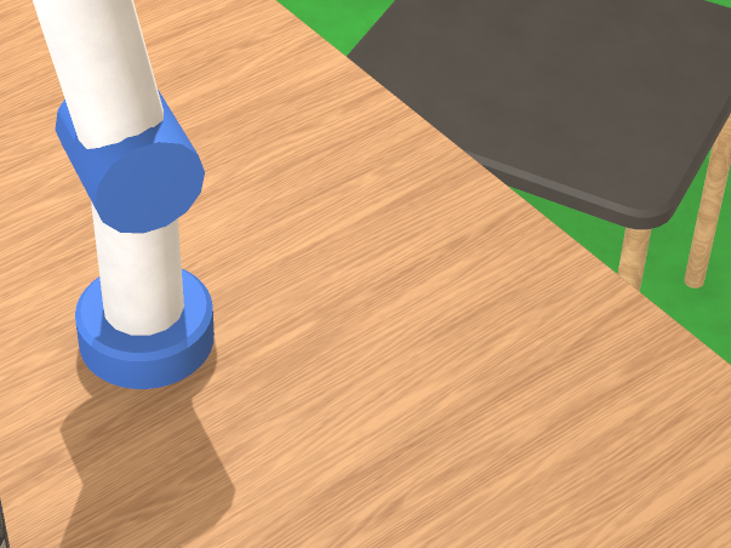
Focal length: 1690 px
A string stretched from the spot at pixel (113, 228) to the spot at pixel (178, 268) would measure 4 inches.
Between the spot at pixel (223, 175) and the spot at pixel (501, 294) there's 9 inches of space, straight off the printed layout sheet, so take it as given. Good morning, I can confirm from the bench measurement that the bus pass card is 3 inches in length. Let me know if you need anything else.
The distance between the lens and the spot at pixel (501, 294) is 46 inches.
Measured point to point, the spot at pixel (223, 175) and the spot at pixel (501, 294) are 9 inches apart.
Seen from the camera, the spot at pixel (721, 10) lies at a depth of 81 inches.
